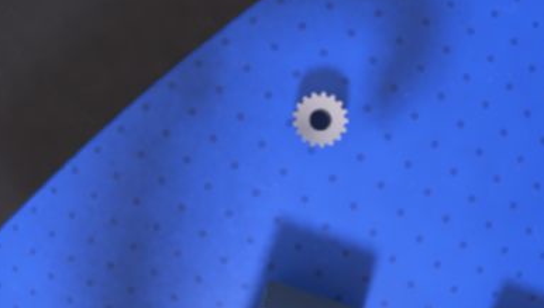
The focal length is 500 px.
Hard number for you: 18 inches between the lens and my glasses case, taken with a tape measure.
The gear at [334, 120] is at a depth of 9 inches.
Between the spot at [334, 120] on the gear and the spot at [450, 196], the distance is 3 inches.
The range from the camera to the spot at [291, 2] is 10 inches.
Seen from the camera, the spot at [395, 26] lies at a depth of 10 inches.
